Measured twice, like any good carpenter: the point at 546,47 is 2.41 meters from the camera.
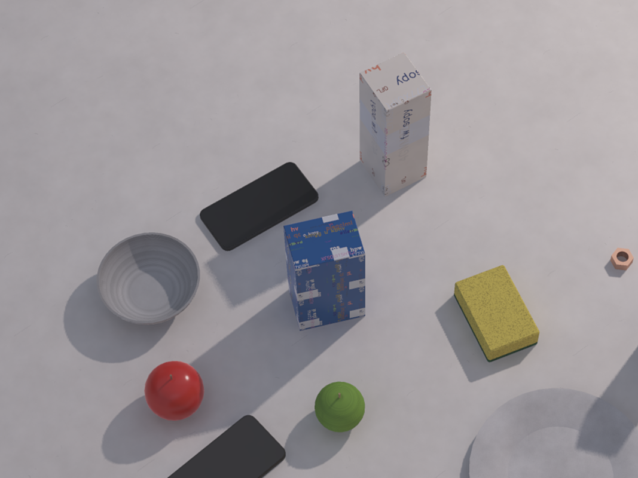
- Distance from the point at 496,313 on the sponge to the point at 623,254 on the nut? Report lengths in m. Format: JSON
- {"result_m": 0.21}
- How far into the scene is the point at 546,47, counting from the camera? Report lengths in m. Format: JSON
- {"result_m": 2.41}
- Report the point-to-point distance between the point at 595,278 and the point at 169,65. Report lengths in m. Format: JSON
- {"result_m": 0.68}
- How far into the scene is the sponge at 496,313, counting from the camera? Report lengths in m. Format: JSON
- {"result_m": 2.16}
